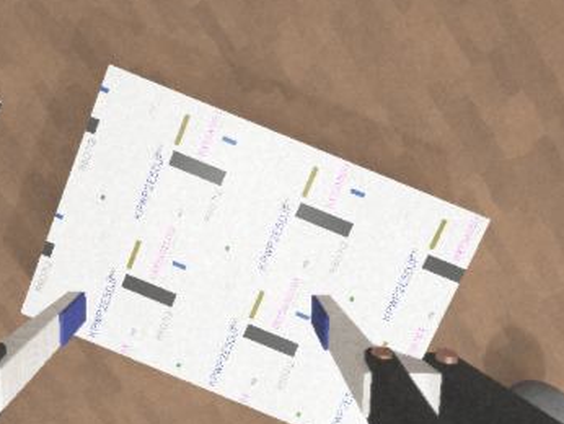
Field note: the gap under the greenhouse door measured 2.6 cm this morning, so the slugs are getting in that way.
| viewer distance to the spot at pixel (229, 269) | 23.9 cm |
